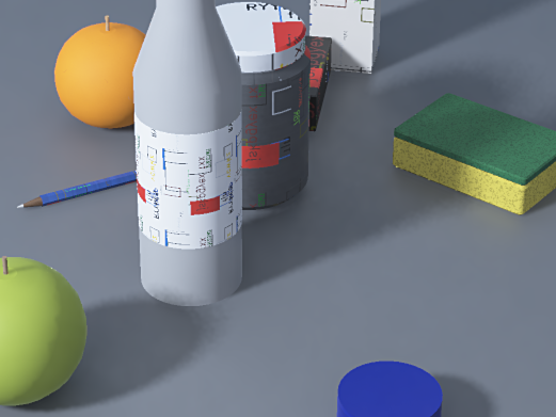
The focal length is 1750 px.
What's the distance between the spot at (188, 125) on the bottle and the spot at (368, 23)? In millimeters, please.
318 mm
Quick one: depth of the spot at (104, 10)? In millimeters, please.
1344 mm
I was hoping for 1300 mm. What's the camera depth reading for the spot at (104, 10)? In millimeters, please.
1344 mm
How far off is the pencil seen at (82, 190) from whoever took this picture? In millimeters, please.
1113 mm
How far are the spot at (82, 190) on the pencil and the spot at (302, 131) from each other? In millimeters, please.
146 mm
